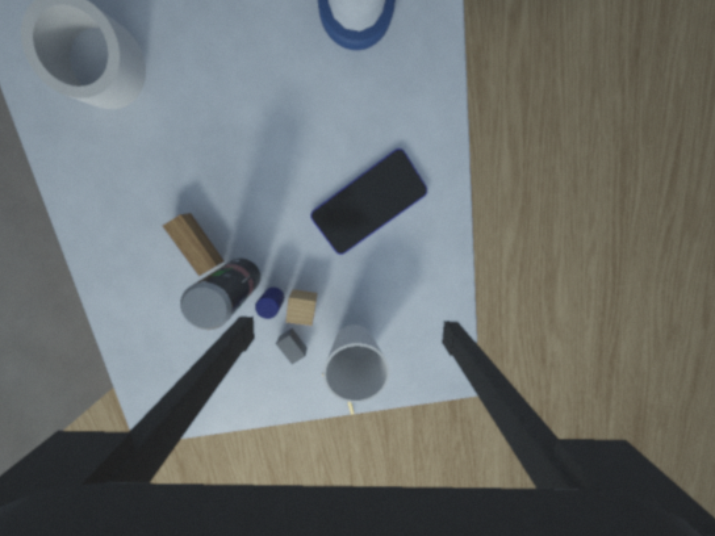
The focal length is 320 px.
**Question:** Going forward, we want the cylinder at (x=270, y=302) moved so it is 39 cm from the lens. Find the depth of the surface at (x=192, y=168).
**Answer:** Around 42.4 cm.

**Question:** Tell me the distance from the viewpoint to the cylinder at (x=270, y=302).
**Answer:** Around 42.2 cm.

